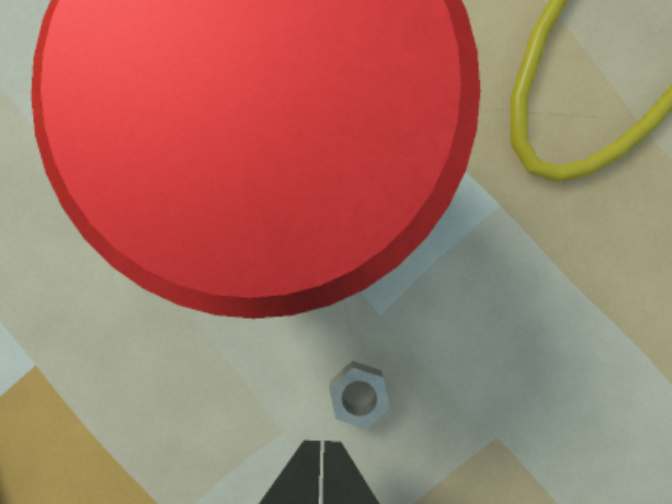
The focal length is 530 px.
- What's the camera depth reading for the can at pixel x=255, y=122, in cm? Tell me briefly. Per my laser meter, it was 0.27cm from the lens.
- I think there's been a mix-up: it looks like 8.3cm, not 0.27cm.
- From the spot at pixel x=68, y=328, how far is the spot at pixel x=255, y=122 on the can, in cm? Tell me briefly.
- About 15.1cm, straight-line.
